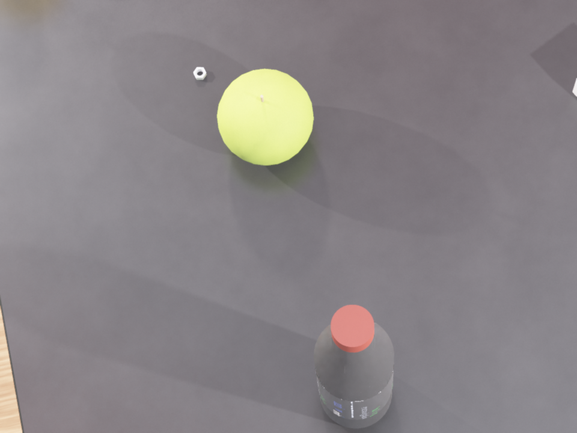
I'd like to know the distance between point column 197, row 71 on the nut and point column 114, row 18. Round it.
about 4 in
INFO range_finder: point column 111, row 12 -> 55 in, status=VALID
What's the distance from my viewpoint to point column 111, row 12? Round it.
55 in
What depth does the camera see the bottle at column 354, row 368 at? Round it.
about 44 in
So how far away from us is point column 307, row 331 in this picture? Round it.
about 51 in
